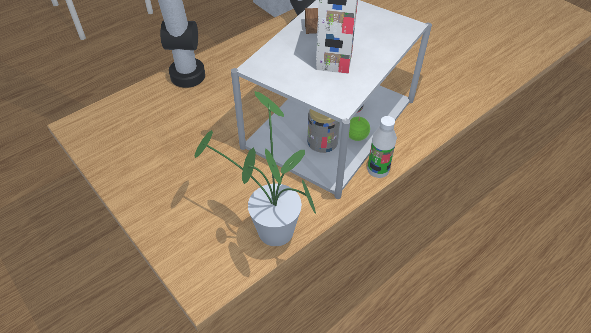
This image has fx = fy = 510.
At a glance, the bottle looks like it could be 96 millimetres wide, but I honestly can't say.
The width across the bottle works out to 50 millimetres.
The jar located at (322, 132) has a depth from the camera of 1156 millimetres.
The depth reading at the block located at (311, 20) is 1117 millimetres.
